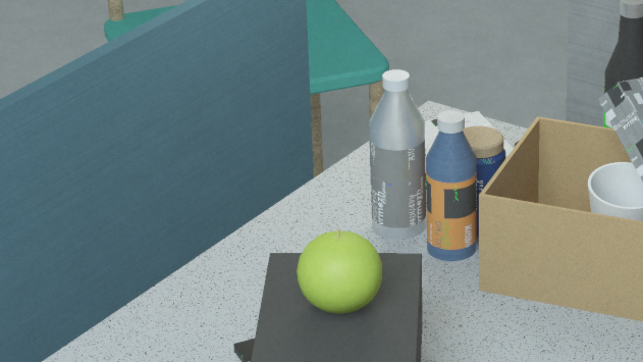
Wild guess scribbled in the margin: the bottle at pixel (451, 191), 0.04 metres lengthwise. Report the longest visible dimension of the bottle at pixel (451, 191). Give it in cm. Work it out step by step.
Depth ≈ 229.7 cm
Endpoints: (451, 111), (451, 260)
Apparent span = 260 − 111 = 149 px
Focal length ≈ 2060 px
Physical span = depth × apparent span / focal length = 229.7 × 149 / 2060 = 16.6 cm
